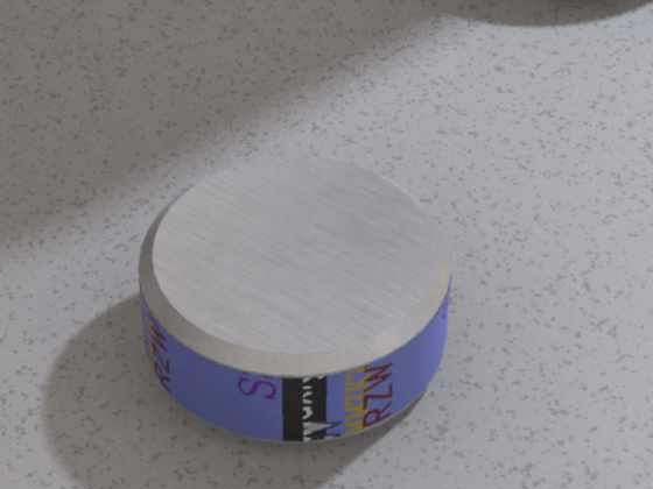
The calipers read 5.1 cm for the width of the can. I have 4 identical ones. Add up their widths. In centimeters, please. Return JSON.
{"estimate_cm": 20.4}
